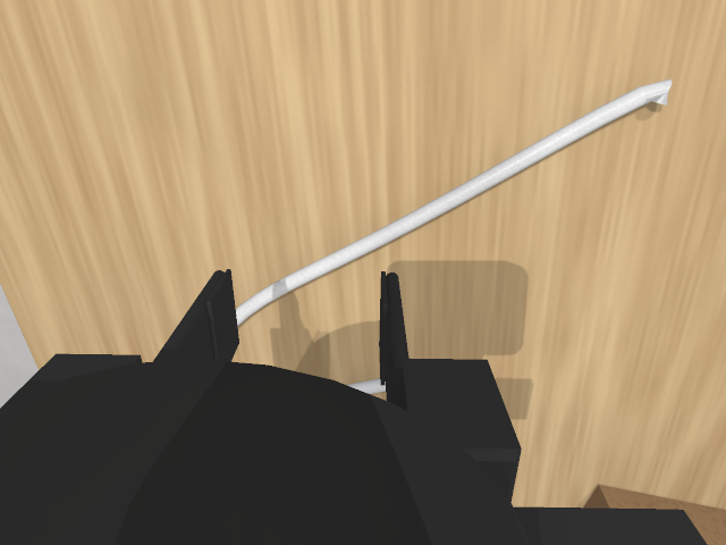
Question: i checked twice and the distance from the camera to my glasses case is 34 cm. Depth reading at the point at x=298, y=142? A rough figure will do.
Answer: Roughly 14 cm

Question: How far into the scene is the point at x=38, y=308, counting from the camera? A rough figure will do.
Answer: Roughly 17 cm

